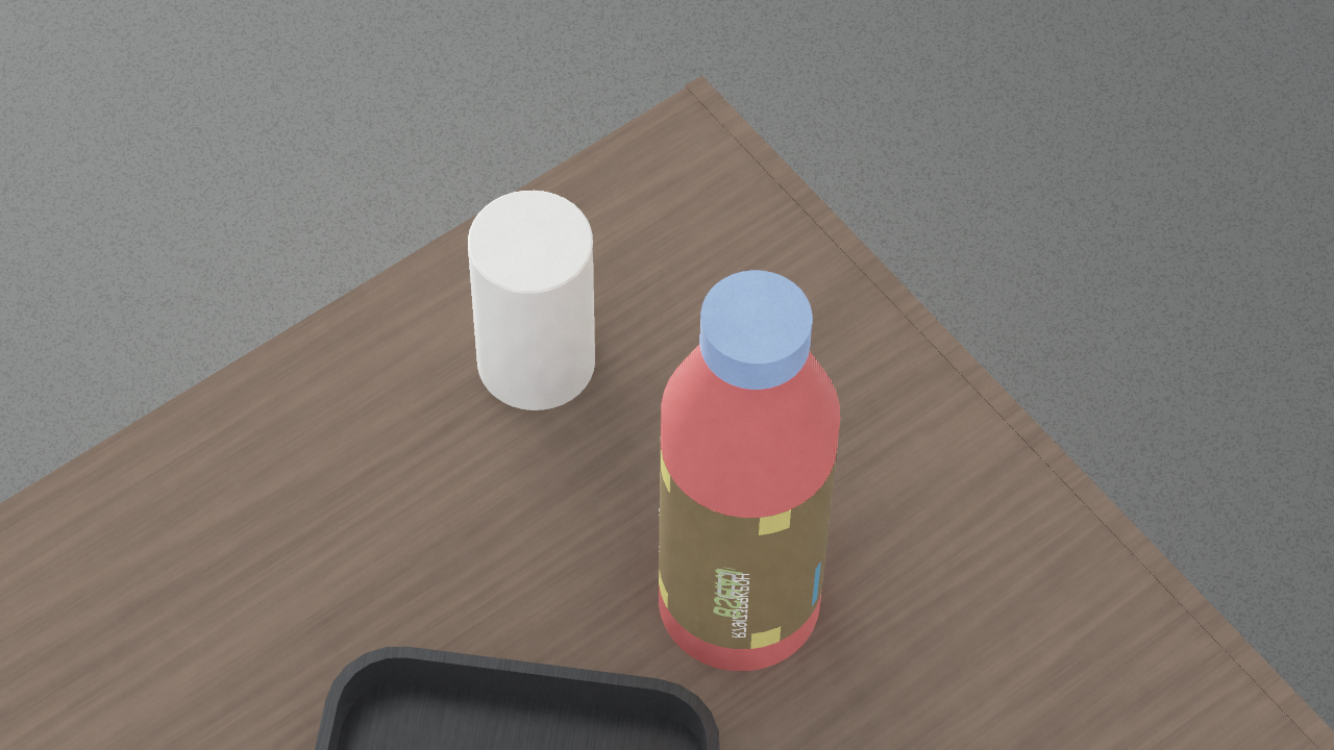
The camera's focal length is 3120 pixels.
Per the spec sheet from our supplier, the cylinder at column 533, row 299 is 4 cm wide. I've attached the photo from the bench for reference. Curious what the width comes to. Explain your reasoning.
Actual size ≈ 4.0 cm (given)
There's nothing to calculate: the width is 4.0 cm.
